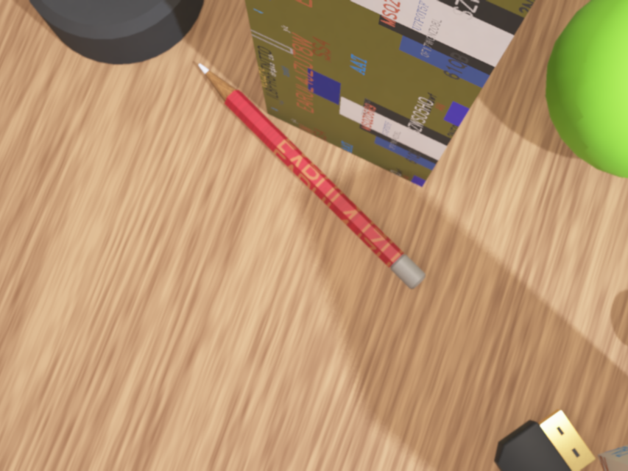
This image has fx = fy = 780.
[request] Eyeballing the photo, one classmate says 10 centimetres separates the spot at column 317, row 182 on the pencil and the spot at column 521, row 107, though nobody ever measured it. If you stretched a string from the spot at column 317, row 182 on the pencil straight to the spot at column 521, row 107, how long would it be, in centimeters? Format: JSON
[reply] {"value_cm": 9.4}
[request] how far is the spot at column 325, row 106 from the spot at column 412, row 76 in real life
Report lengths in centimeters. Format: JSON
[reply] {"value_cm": 6.8}
